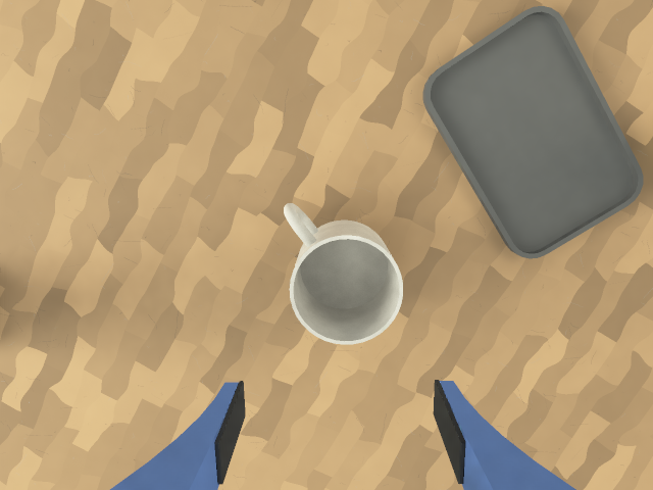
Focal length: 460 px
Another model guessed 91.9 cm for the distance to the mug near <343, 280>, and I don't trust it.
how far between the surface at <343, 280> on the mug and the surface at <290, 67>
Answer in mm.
Somewhere around 199mm.
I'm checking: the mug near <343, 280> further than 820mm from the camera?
no
